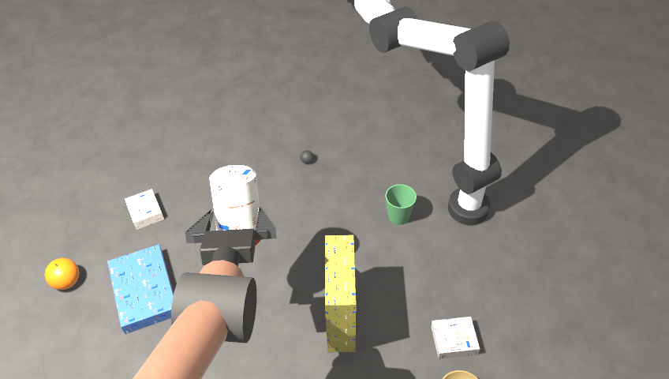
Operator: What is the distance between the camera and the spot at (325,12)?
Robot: Roughly 211.2 cm.
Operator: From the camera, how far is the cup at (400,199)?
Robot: Somewhere near 154.2 cm.
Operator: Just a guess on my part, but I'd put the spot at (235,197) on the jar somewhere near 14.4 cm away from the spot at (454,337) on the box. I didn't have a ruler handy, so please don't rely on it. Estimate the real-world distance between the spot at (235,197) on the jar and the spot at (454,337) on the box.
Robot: Looks like 55.6 cm.
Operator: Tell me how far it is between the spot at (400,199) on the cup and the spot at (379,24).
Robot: Close to 43.8 cm.
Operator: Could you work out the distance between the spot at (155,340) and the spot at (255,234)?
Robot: Roughly 44.1 cm in a straight line.
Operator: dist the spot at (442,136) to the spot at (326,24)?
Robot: My estimate is 62.2 cm.
